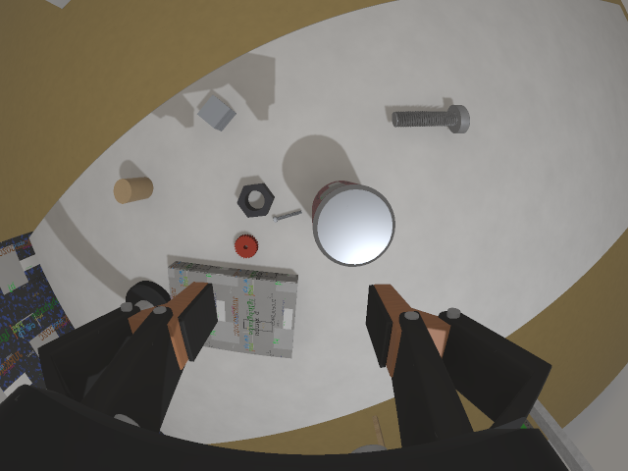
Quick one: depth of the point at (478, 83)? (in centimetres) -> ~29.3 centimeters
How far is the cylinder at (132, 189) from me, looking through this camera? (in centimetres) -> ~27.5 centimeters
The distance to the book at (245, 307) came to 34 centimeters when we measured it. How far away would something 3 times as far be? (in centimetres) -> 102 centimeters
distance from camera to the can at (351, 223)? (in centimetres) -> ~22.9 centimeters
